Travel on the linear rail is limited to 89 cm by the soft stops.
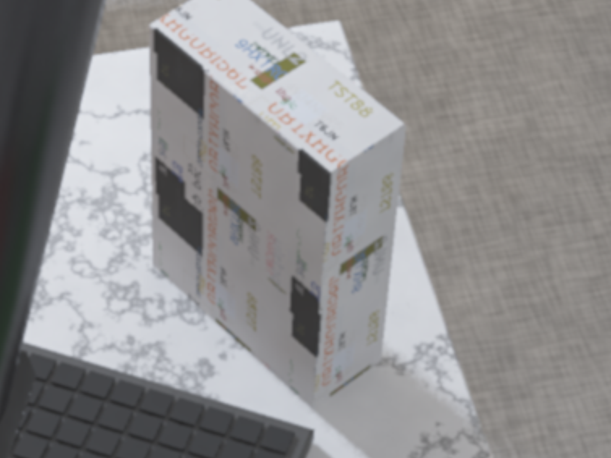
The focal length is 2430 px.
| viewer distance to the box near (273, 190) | 136 cm |
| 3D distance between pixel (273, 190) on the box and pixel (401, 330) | 19 cm |
